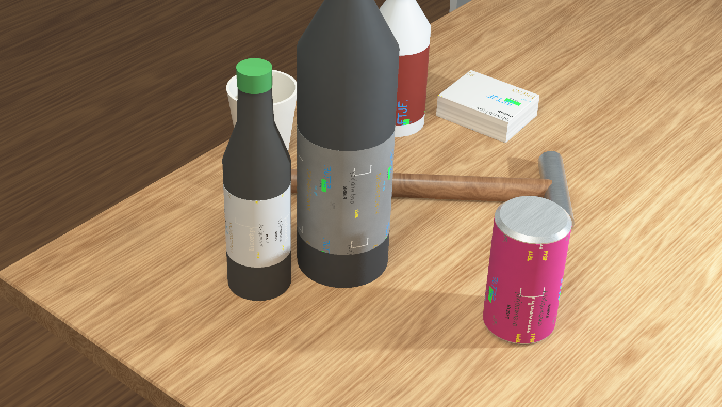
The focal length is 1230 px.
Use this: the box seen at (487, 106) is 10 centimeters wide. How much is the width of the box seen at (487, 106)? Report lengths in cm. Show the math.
True size = 10.0 cm (given)
So the width is 10.0 cm.
